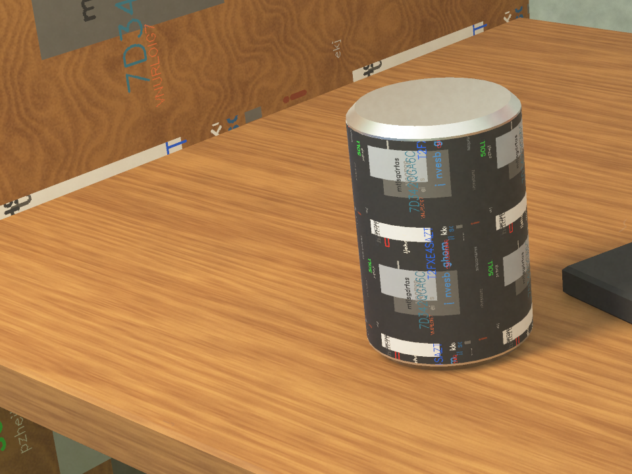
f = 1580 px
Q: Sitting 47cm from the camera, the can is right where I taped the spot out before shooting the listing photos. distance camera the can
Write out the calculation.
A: Distance = 47.0 cm, as given
So the depth is 47.0 cm.
